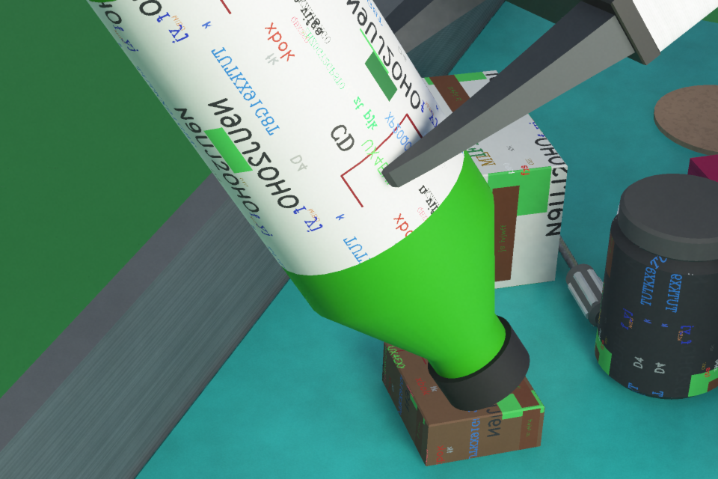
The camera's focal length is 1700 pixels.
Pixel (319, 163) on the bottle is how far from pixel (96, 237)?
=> 194.2 centimetres
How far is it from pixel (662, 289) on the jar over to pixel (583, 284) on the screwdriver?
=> 11.1 centimetres
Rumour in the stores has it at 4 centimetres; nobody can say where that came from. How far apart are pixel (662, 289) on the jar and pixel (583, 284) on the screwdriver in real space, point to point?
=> 11.1 centimetres
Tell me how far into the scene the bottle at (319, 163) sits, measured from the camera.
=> 46.4 centimetres
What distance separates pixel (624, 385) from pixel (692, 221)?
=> 10.8 centimetres
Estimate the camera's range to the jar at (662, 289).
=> 92 centimetres
